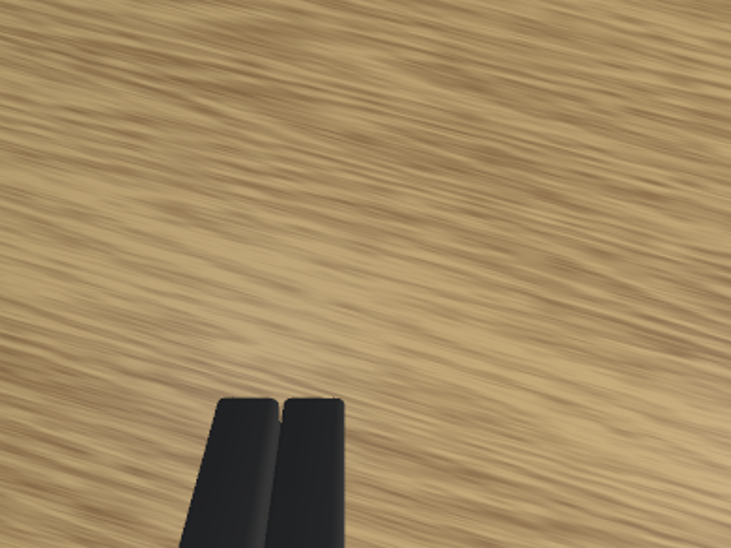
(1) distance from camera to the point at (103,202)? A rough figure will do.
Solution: 14 cm
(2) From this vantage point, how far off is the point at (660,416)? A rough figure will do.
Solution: 14 cm
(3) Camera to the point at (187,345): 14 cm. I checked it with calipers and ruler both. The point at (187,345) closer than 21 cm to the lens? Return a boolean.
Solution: true
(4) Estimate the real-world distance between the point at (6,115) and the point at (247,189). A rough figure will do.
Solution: 6 cm
